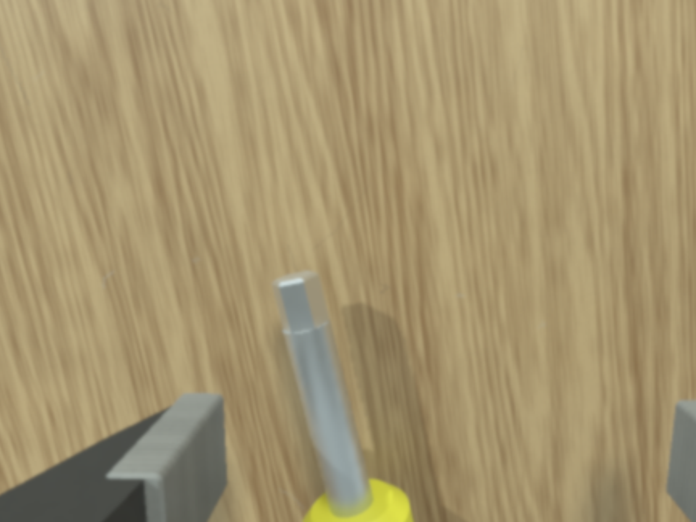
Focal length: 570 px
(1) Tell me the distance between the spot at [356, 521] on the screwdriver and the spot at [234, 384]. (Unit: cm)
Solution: 4.1
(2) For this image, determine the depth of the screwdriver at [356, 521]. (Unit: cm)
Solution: 11.3
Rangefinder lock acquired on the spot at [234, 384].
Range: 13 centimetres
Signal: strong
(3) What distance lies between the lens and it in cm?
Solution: 13
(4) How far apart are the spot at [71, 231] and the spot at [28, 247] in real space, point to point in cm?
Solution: 1
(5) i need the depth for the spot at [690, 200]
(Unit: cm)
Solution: 11.3
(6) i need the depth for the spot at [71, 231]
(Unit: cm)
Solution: 12.6
